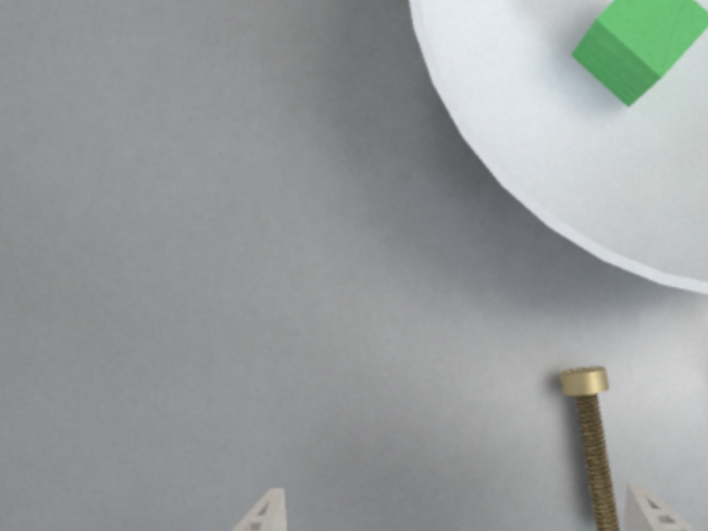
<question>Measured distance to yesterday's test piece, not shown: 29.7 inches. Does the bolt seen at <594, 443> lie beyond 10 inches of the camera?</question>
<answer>no</answer>
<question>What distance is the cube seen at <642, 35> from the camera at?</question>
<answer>roughly 8 inches</answer>
